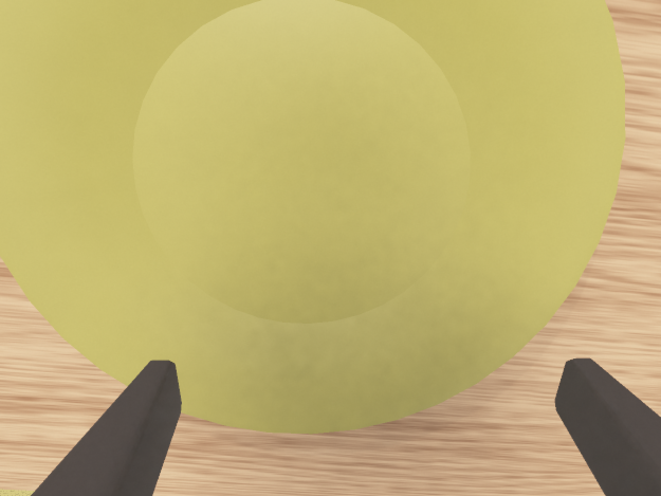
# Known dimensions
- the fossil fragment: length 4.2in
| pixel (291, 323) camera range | 7.8in |
